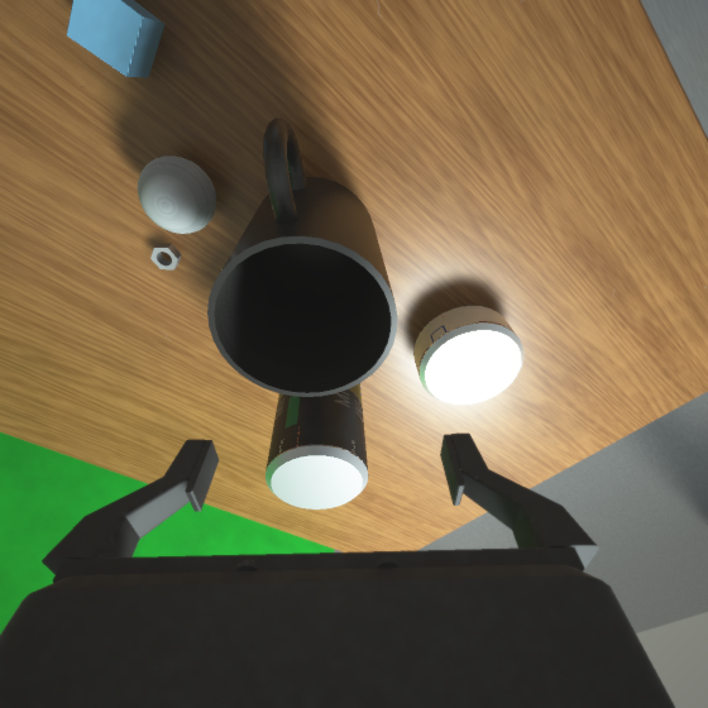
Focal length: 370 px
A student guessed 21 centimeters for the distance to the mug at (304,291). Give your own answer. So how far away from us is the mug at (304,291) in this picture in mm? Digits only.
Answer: 281
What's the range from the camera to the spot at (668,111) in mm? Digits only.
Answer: 224
